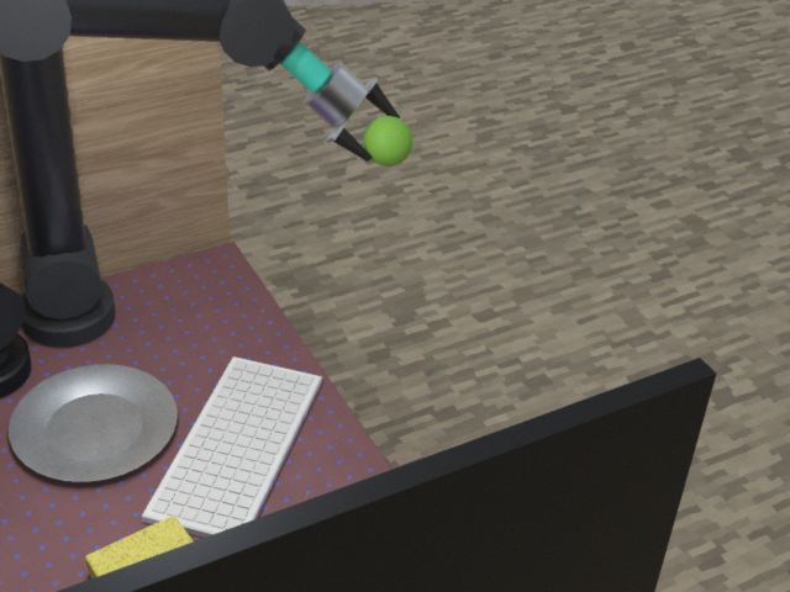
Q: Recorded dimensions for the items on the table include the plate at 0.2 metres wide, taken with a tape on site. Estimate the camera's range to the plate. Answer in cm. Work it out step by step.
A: True span = 20.0 cm, as given
Opposite edges: (11, 443), (174, 402)
Span in pixels = sqrt((174 - 11)^2 + (443 - 402)^2) = 168 px
Focal length: about 1240 px
Depth = focal length * true span / span in pixels = 1240 * 20.0 / 168 = 147.6 cm
